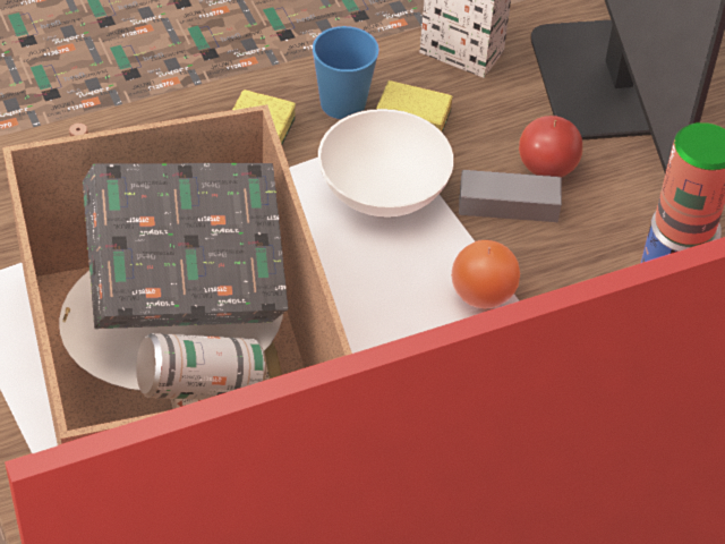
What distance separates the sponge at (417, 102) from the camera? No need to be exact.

Around 2.3 metres

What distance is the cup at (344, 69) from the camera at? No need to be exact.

Around 2.3 metres

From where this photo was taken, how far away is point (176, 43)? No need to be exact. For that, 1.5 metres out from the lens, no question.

1.5 metres

